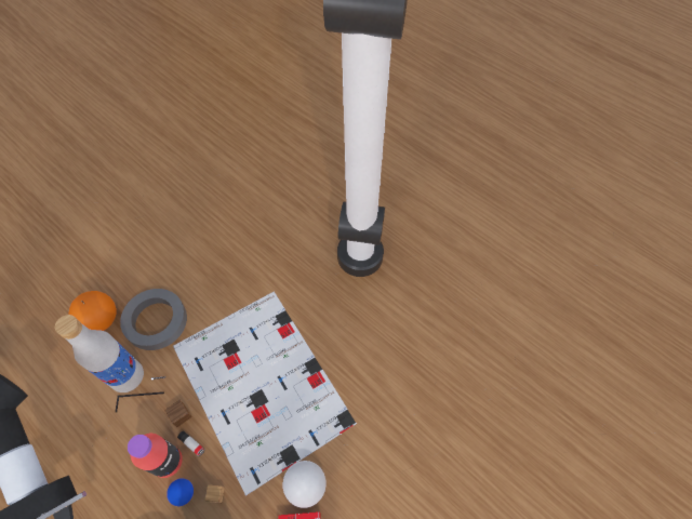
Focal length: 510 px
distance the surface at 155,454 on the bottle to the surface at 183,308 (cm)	29
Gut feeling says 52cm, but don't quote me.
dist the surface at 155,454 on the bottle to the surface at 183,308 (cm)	29
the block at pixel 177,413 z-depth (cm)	85
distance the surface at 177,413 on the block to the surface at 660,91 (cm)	134
